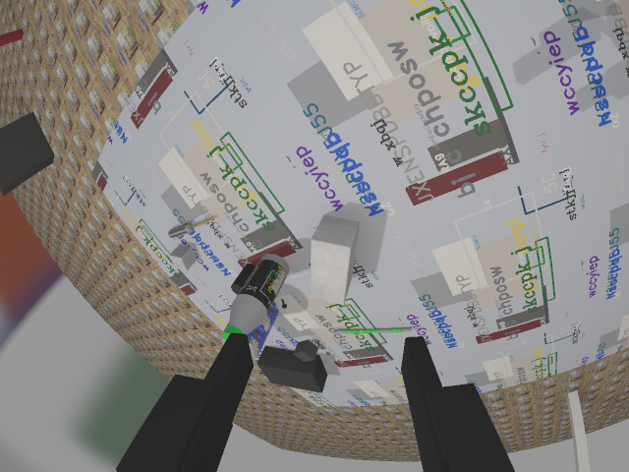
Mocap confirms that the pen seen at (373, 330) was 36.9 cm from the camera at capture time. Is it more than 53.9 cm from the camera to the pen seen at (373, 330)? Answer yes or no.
No
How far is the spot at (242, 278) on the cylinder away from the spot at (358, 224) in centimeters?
16.4 cm
